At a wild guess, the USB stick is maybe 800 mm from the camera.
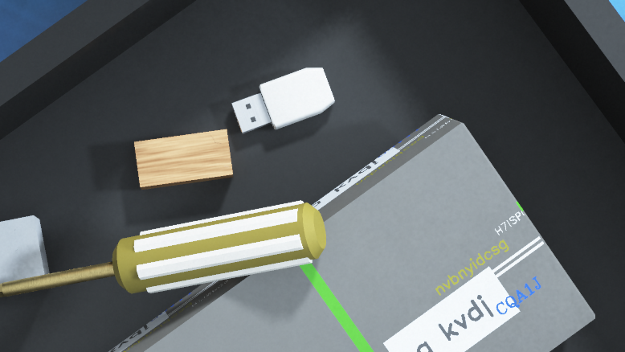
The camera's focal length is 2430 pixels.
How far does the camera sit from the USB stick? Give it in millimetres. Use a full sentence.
The distance from the camera to the USB stick is 910 millimetres.
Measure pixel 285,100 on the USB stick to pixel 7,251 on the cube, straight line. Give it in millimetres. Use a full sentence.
Going straight from pixel 285,100 on the USB stick to pixel 7,251 on the cube covers 118 millimetres.
